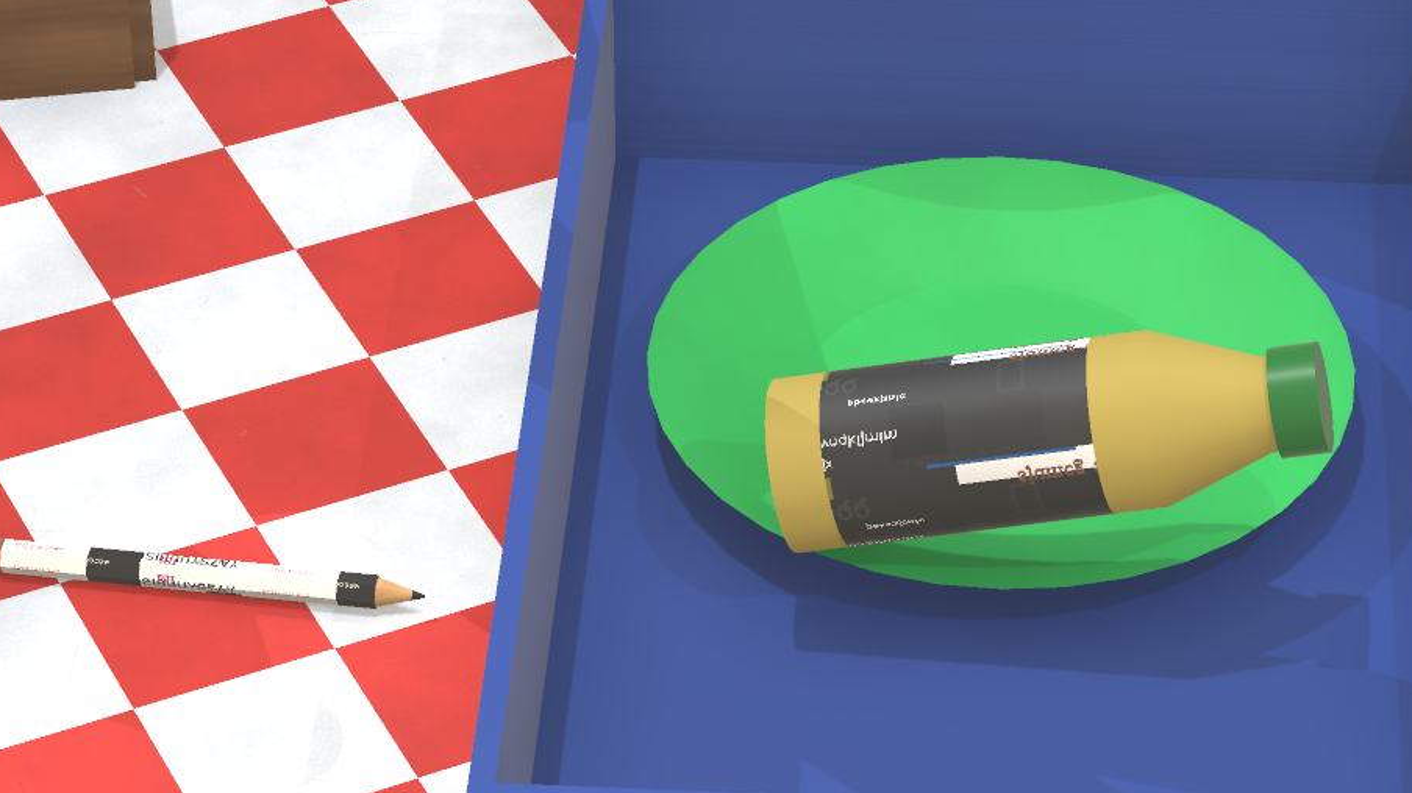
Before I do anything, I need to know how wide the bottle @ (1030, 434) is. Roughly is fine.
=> about 5 centimeters
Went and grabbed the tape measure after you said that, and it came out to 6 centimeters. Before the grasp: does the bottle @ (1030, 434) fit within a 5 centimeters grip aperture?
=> nope
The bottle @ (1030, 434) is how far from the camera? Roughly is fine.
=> about 186 centimeters
